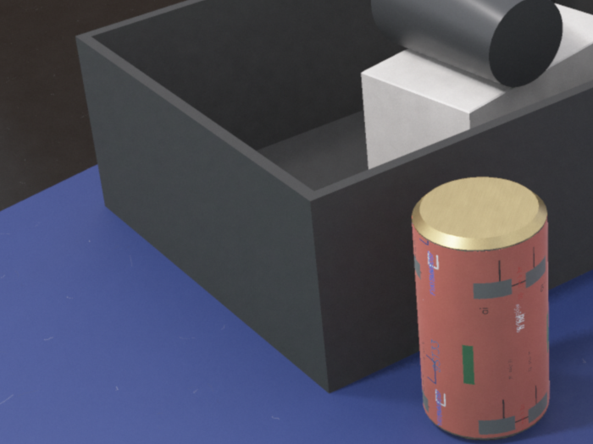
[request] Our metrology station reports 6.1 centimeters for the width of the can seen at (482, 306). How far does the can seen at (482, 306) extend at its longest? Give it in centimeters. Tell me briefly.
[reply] The span of the can seen at (482, 306) along its longest direction is 12.7 centimeters.
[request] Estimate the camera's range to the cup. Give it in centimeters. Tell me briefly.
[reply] Seen from the camera, the cup lies at a depth of 93.6 centimeters.
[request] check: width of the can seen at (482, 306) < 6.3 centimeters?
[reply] yep
